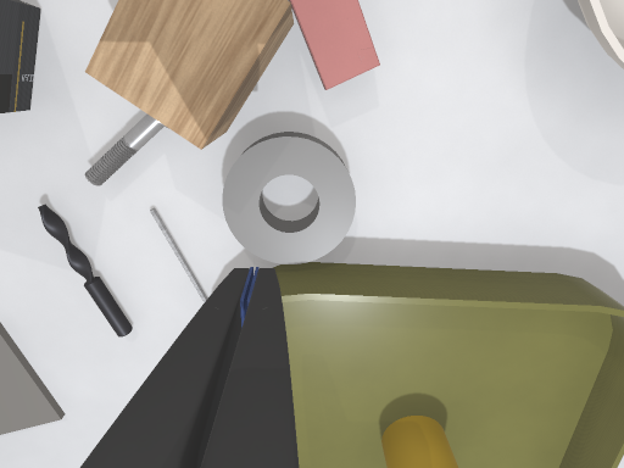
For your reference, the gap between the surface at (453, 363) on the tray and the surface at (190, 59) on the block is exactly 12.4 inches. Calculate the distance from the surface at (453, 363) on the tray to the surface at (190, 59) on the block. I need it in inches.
12.4 inches
